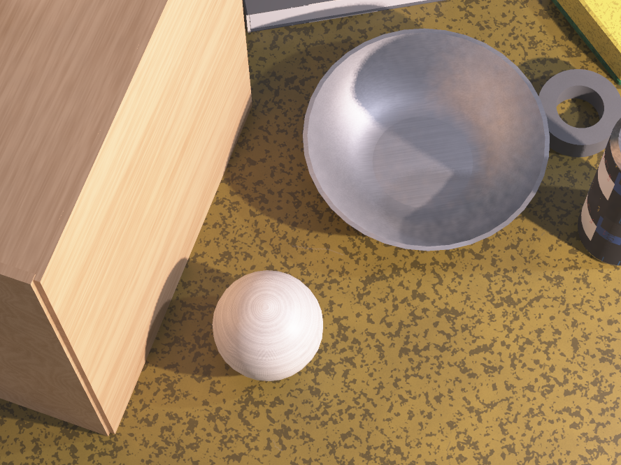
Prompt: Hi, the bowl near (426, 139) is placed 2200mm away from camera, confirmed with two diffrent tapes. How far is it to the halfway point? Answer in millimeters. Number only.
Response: 1100

